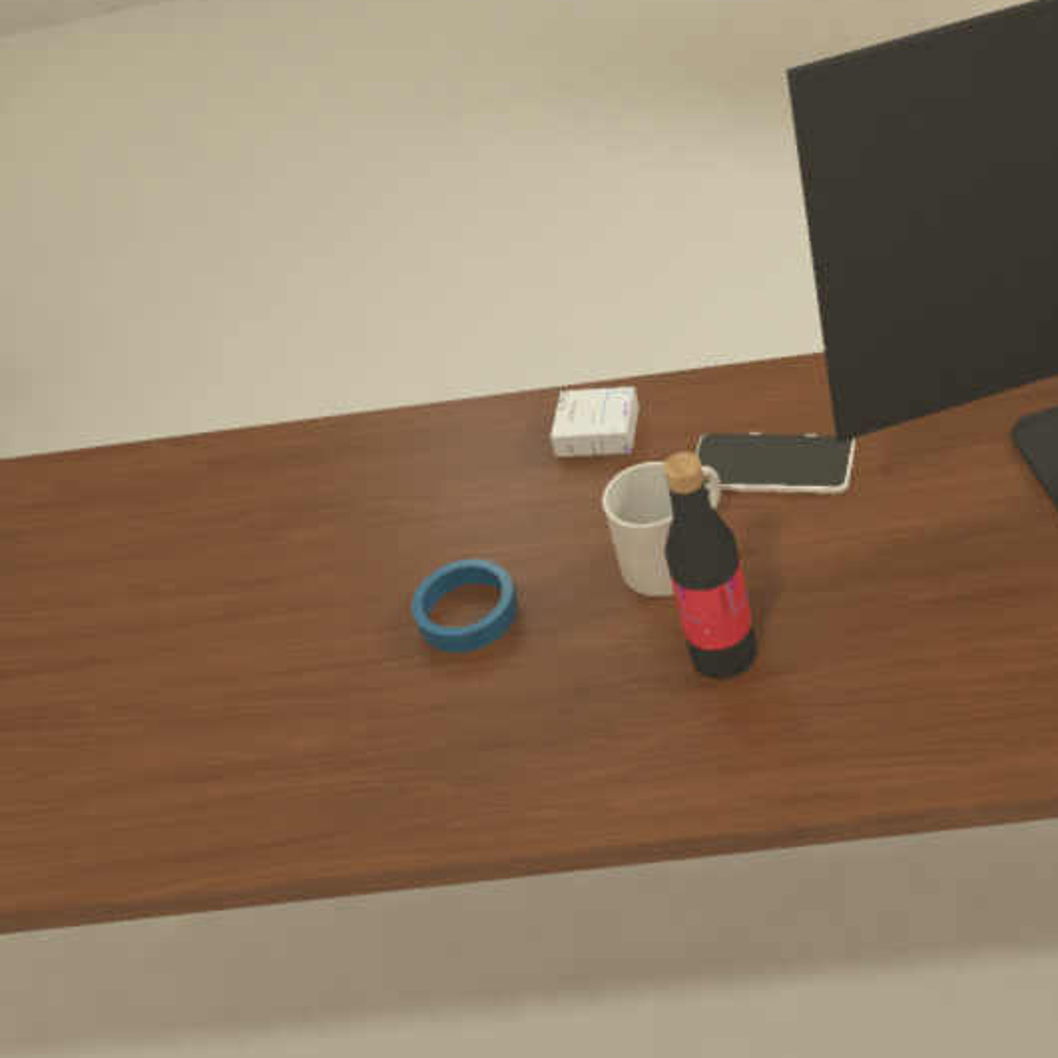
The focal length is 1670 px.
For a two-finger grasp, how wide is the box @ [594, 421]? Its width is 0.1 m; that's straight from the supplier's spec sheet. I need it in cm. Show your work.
True size = 10.0 cm (given)
There's nothing to calculate: the width is 10.0 cm.
